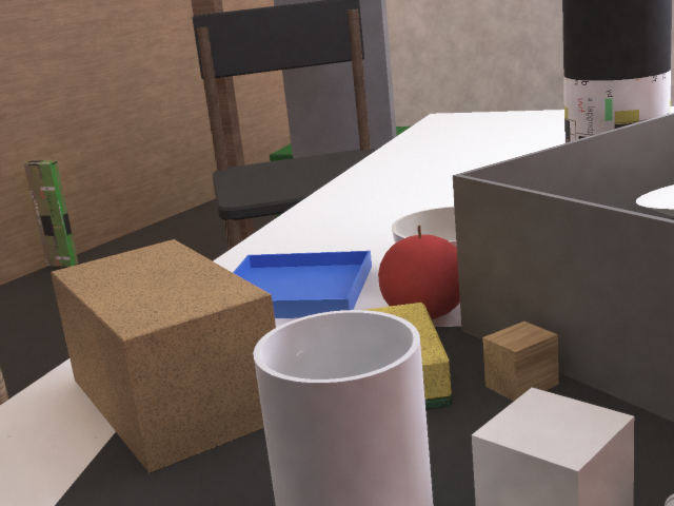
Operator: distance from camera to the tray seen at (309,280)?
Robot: 77.7 cm
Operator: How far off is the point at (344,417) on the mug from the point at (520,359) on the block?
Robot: 19.5 cm
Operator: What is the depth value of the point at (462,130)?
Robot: 134.7 cm
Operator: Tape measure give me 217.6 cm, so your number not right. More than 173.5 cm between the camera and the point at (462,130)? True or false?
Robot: true
